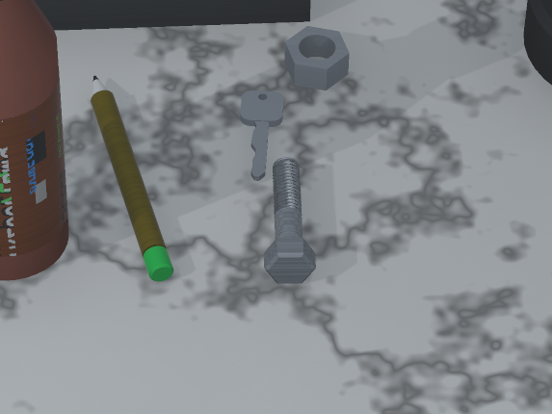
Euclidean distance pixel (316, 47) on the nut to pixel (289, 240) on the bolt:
13 cm
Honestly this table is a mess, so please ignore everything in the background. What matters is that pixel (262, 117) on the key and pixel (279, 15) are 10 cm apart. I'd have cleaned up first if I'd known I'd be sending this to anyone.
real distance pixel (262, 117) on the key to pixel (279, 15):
10 cm
